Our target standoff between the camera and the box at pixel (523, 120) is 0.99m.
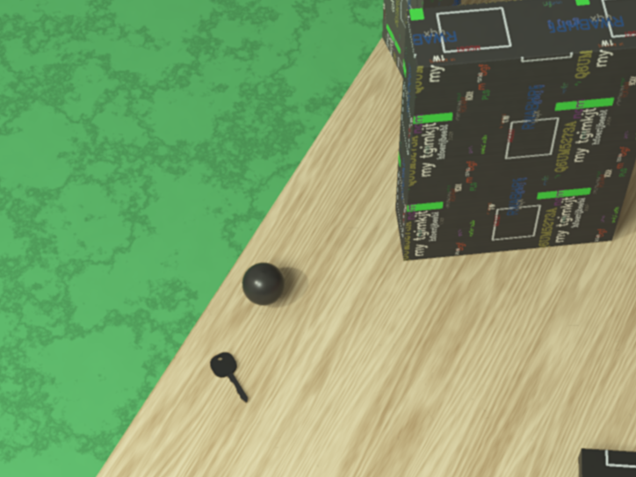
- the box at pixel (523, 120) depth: 1.24m
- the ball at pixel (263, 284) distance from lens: 1.36m
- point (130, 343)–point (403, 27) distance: 0.84m
